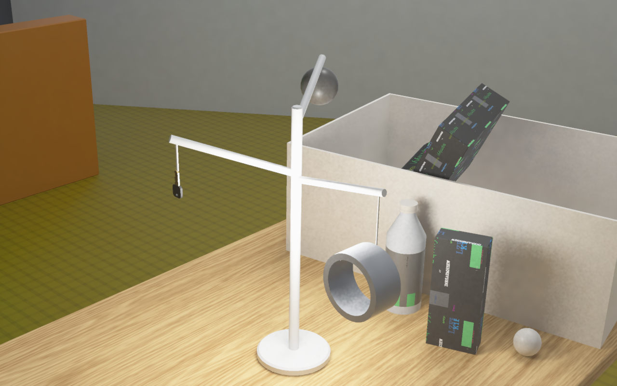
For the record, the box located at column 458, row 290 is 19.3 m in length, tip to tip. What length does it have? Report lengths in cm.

19.3 m can't be right. It looks like about 19.3 cm.

